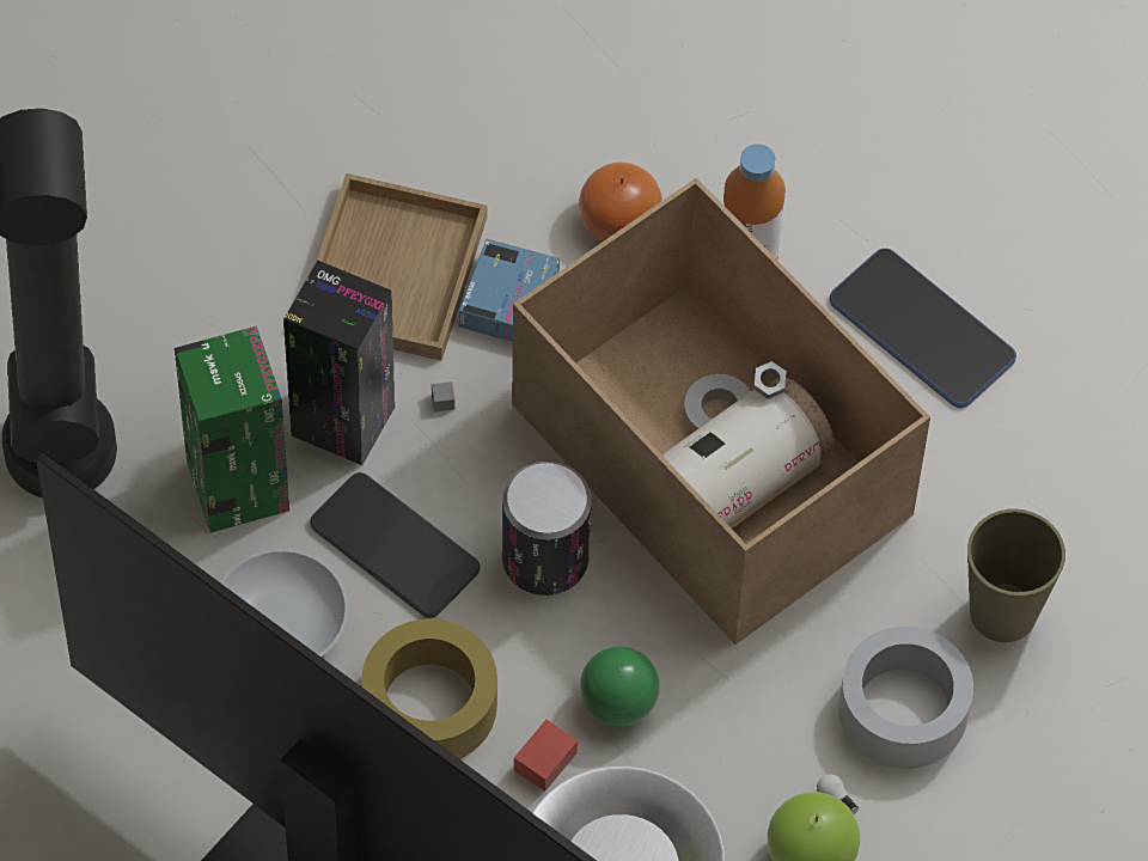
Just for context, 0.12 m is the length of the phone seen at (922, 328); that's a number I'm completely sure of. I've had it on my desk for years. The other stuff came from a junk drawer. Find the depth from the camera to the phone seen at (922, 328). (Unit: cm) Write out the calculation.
True span ≈ 12.0 cm (your figure)
Opposite edges: (854, 271), (991, 384)
Apparent span = sqrt((991 - 854)^2 + (384 - 271)^2) = 178 px
Focal length ≈ 4680 px
Depth = focal length * true span / apparent span = 4680 * 12.0 / 178 = 315.5 cm
